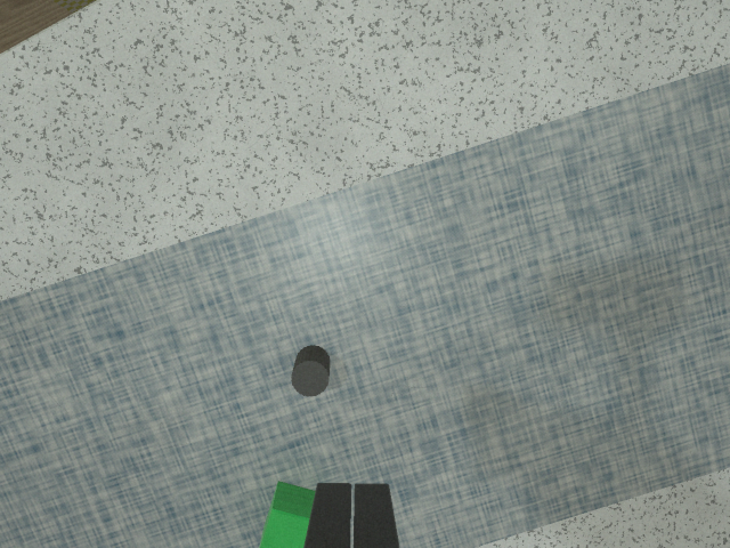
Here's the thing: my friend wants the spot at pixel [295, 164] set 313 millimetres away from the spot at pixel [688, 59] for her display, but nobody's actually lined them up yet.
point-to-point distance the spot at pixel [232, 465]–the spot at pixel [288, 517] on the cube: 52 millimetres
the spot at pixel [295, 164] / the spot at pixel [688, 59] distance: 233 millimetres
